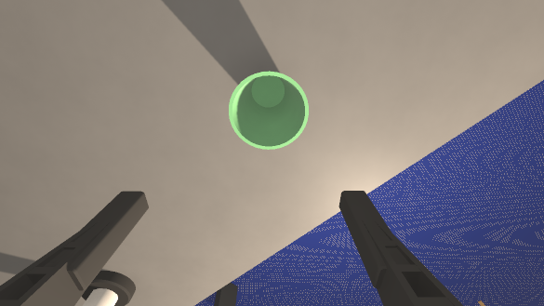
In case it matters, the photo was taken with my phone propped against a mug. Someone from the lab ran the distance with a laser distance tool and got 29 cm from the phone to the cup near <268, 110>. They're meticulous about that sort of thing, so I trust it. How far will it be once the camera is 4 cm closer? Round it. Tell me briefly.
That comes to 25 cm.
